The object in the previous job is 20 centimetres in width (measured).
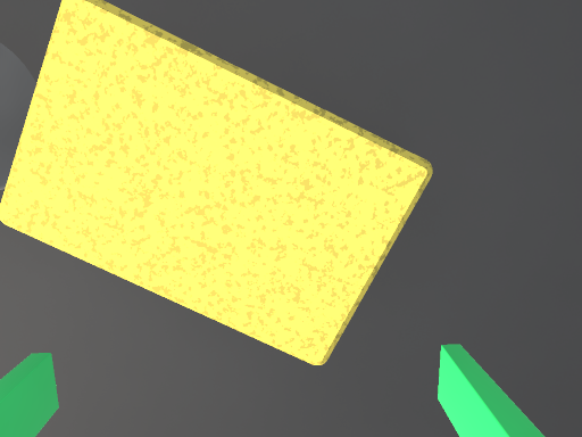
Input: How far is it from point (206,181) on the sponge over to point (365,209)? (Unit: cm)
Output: 4.4 centimetres.
